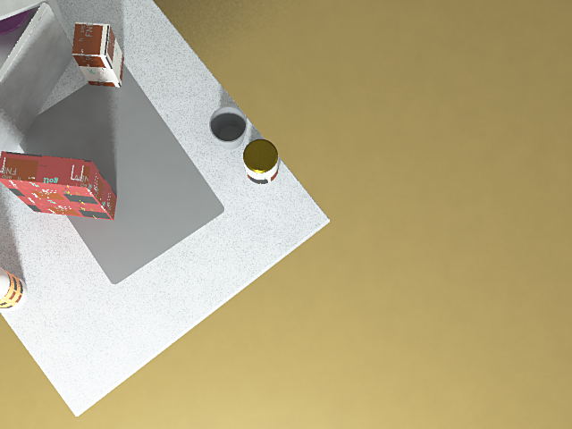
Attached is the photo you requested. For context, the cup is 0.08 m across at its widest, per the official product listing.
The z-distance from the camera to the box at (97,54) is 2.09 m.
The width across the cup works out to 0.08 m.
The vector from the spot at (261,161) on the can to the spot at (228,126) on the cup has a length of 0.16 m.
